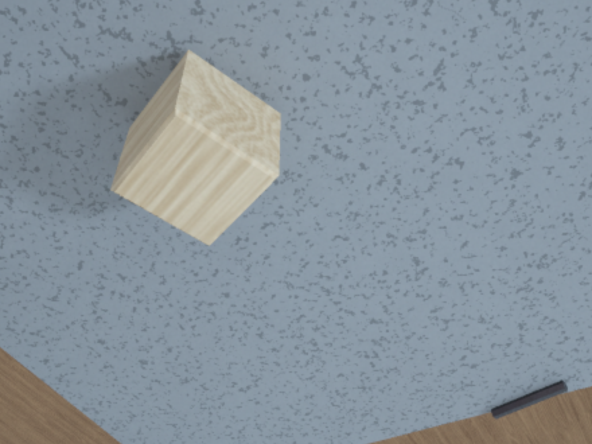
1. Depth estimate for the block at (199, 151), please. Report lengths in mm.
Approx. 215 mm.
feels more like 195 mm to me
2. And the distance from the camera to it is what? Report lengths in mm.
Approx. 215 mm.
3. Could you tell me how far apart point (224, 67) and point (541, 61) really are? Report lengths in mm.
Approx. 108 mm.
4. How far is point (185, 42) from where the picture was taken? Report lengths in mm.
Approx. 234 mm.
